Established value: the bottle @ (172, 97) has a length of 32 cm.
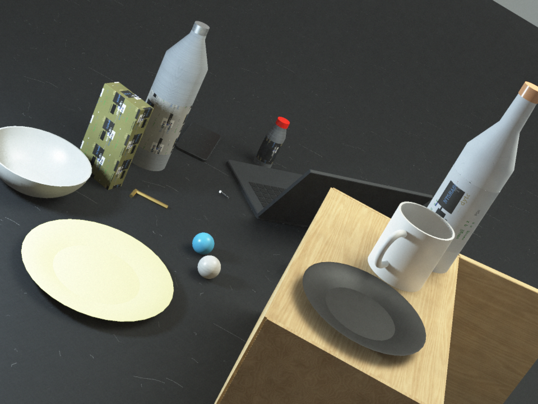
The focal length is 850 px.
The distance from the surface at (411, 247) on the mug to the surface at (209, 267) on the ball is 44.3 cm.
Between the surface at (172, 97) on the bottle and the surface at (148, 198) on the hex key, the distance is 20.3 cm.
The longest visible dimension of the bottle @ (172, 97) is 32 cm.
